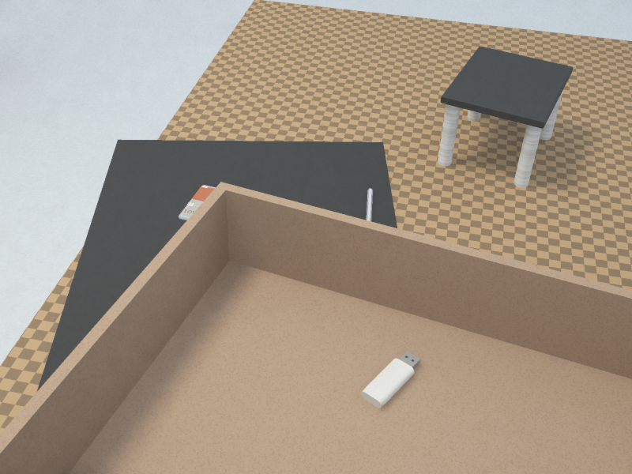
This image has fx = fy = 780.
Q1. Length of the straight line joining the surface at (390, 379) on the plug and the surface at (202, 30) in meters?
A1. 2.037m.

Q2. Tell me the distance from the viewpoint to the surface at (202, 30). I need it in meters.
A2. 2.404m.

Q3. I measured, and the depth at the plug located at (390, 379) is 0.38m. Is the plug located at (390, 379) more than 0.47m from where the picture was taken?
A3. No.

